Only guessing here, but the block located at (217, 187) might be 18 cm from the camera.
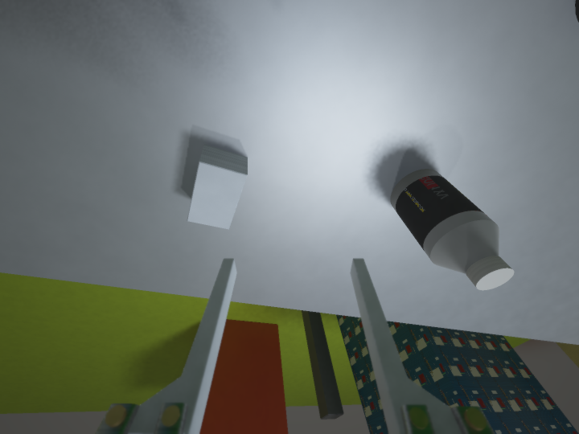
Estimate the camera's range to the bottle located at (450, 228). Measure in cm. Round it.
22 cm
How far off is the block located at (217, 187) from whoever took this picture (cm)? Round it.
23 cm
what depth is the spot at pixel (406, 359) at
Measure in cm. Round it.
107 cm
